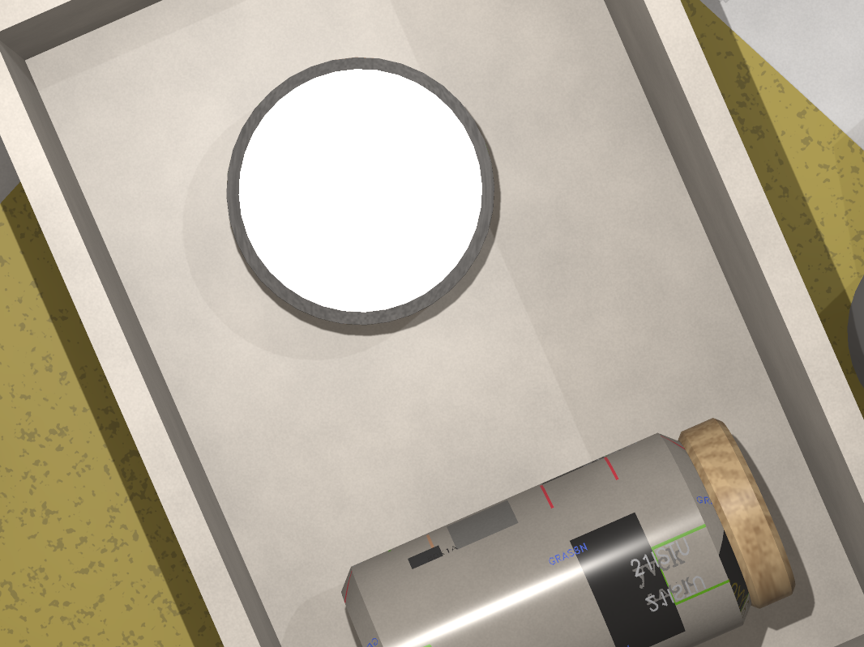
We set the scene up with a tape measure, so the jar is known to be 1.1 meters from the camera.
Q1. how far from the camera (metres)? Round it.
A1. The depth is 1.1 meters.

